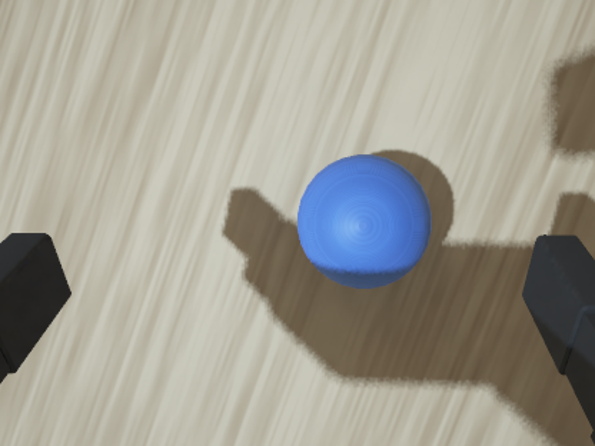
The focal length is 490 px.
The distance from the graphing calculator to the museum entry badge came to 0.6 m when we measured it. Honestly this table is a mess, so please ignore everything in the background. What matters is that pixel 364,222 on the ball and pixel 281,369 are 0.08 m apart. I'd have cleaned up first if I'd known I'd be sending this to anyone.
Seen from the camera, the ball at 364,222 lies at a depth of 0.14 m.
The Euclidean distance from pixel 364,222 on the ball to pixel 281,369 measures 0.08 m.
